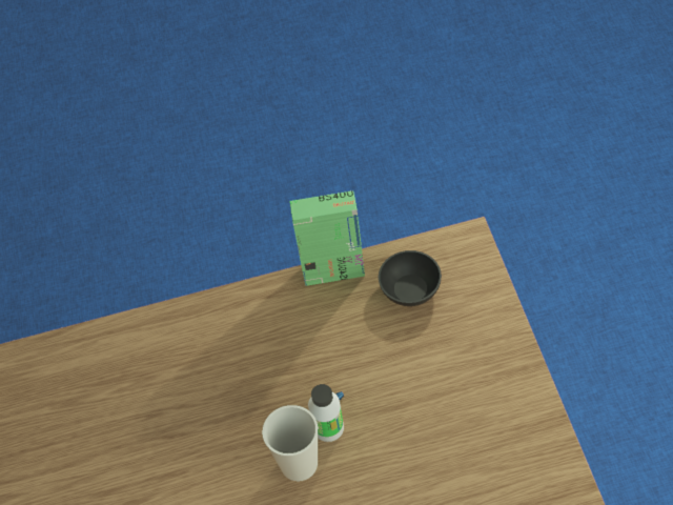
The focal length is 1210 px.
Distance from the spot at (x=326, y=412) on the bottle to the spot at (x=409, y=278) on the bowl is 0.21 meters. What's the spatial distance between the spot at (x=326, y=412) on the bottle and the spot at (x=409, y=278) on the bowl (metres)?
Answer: 0.21 meters
